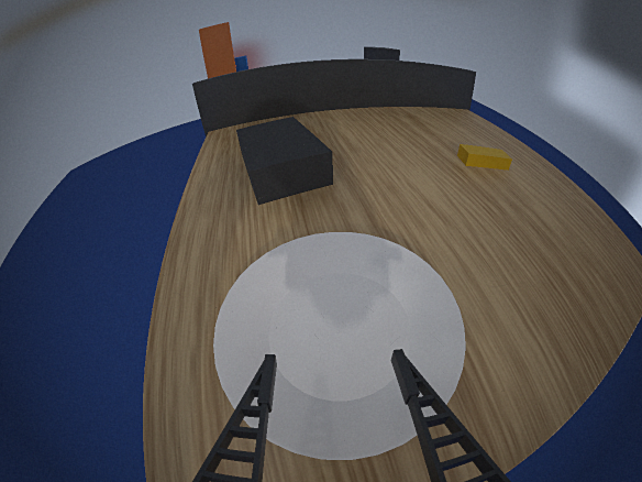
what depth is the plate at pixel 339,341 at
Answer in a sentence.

The camera is 8.1 inches from the plate at pixel 339,341.

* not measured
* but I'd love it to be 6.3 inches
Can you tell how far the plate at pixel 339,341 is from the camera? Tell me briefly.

8.1 inches from the camera.

